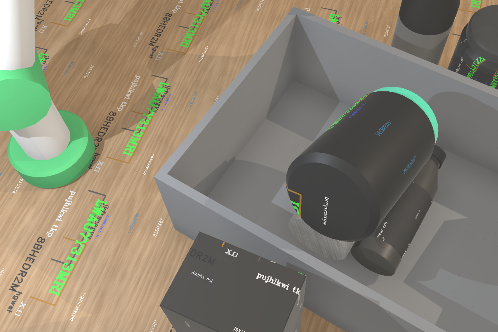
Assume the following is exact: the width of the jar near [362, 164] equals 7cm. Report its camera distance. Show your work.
True span ≈ 7.0 cm (from the question)
Edge pixels: (331, 125), (399, 198)
Apparent span = √((399 − 331)² + (198 − 125)²) = 100 px
Focal length ≈ 550 px
Depth = focal length × true span ÷ apparent span = 550 × 7.0 ÷ 100 = 38.5 cm
